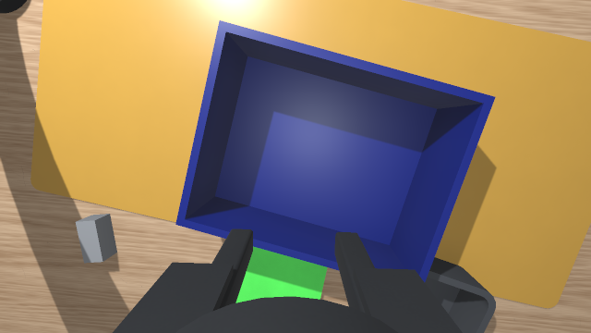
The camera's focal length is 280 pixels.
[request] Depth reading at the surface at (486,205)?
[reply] 332 mm
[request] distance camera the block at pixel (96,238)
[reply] 336 mm
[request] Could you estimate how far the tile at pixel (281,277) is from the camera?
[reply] 351 mm
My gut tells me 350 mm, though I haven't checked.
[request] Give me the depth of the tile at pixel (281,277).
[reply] 351 mm
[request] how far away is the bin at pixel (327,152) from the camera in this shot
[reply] 328 mm
